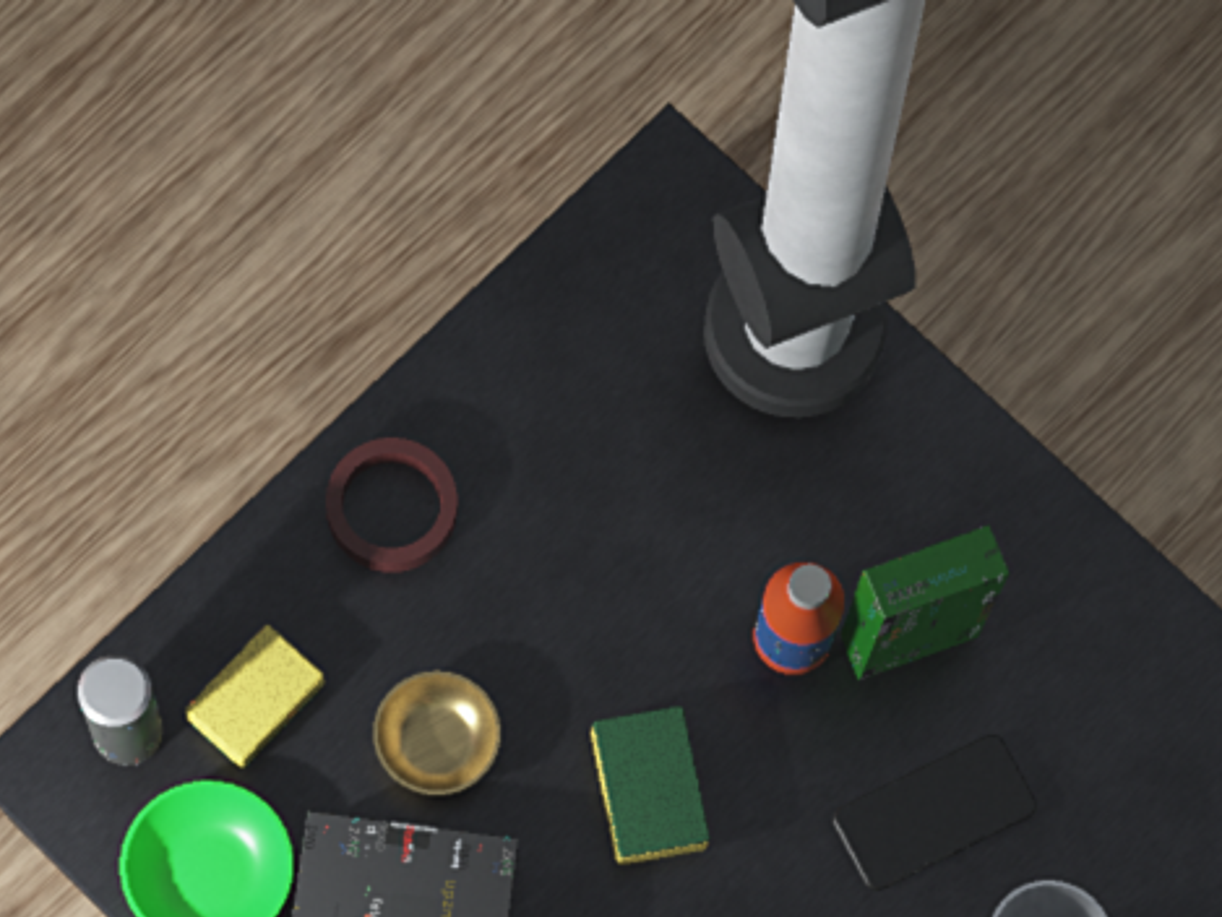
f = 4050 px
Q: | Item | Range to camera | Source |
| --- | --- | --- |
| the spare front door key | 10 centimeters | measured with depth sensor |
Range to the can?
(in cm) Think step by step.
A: Actual size ≈ 5.3 cm
Edge pixels: (86, 721), (155, 698)
Apparent size = √((155 - 86)² + (721 - 698)²) = 73 px
Depth = focal length × actual size / apparent size = 4050 × 5.3 / 73 = 294.0 cm
